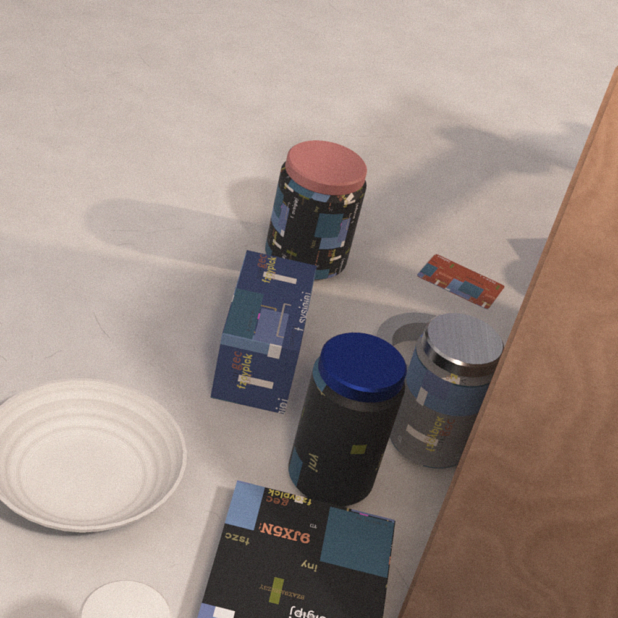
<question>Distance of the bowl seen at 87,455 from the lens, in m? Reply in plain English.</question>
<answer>Around 0.917 metres.</answer>
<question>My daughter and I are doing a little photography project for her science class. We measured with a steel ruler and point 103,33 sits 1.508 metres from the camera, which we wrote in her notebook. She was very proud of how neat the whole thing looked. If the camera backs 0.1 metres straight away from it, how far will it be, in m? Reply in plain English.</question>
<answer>That would be 1.608 metres.</answer>
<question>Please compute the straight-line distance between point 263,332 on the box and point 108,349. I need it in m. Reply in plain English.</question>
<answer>I get 0.159 metres.</answer>
